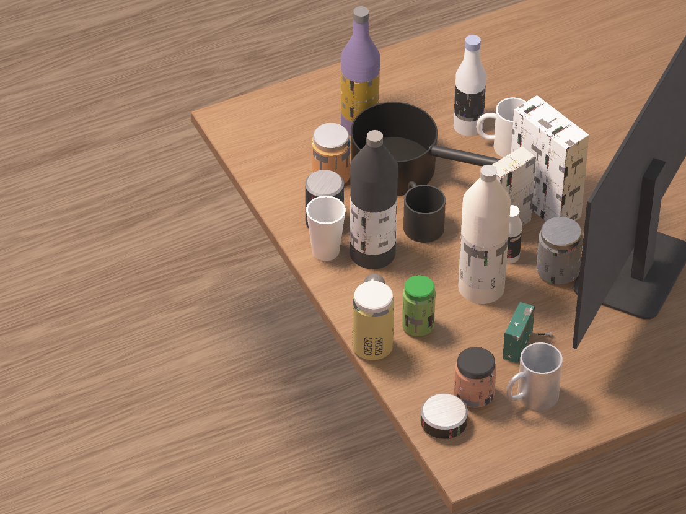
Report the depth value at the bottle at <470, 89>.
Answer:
Looks like 17.7 feet.
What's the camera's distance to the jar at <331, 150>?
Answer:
Around 17.4 feet.
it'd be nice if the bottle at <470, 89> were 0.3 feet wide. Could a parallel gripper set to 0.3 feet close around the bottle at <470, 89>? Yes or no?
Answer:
yes
